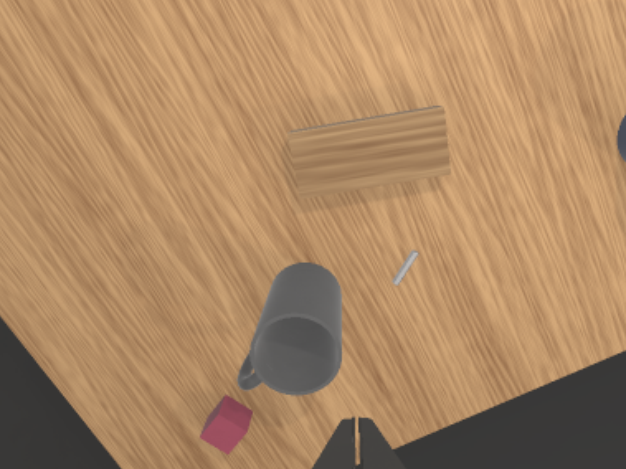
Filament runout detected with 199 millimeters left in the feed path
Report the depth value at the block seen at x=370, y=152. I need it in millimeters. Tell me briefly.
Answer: About 387 millimeters.
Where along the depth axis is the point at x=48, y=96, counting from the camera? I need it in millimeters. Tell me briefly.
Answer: Estimated at 423 millimeters.
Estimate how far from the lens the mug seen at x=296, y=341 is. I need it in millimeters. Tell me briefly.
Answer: 435 millimeters, roughly.
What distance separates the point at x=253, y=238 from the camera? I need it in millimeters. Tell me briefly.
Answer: The camera is 445 millimeters from the point at x=253, y=238.
